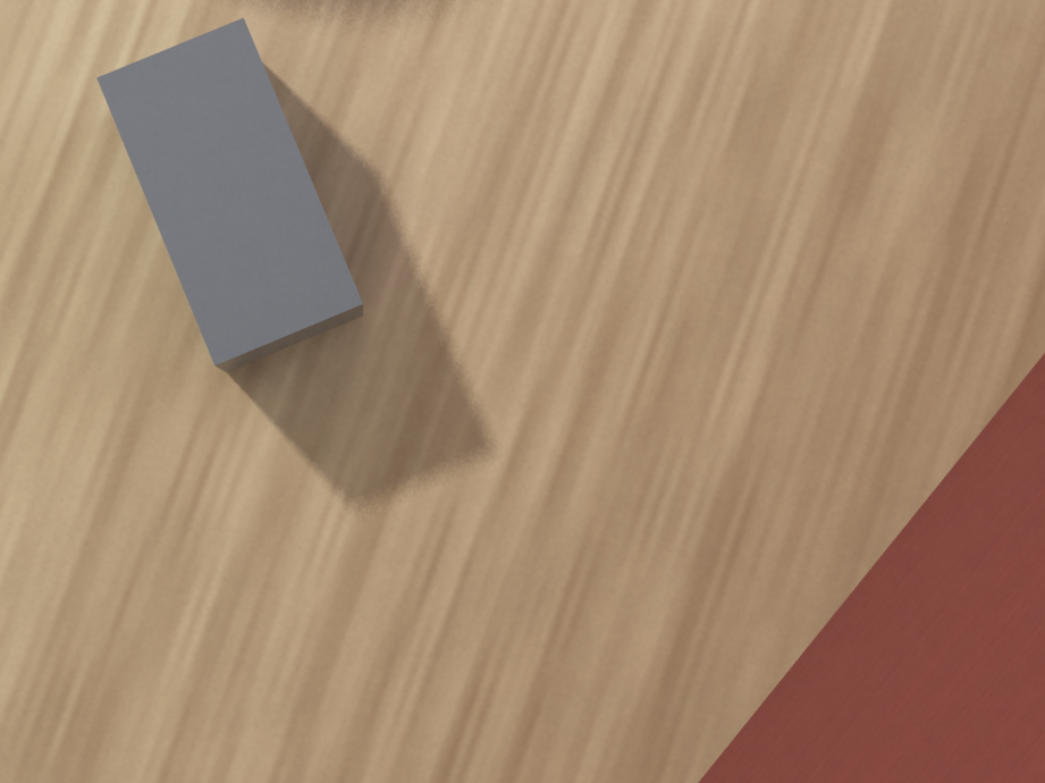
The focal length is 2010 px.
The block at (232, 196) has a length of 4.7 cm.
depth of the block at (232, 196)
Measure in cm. About 29.3 cm.
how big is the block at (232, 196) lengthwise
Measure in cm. 4.7 cm.
